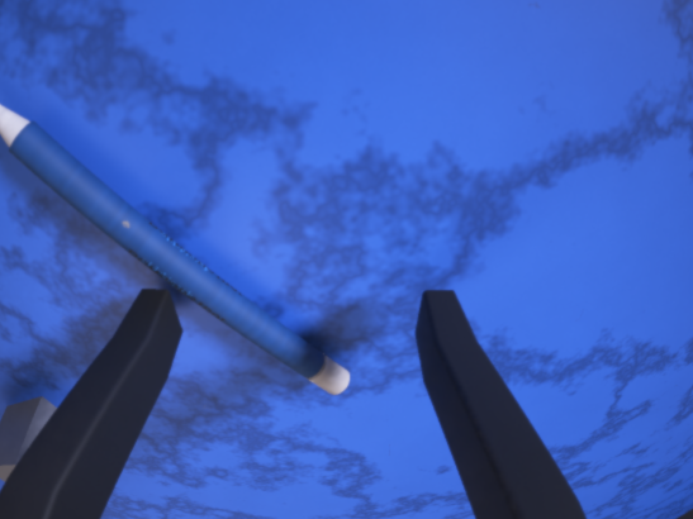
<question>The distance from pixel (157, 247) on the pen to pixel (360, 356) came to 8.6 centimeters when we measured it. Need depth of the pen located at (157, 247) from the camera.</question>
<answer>~11.1 centimeters</answer>
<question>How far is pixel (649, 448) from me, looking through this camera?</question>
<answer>~28.7 centimeters</answer>
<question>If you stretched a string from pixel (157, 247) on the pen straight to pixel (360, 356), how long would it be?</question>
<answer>8.6 centimeters</answer>
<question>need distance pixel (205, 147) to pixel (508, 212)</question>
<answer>~9.1 centimeters</answer>
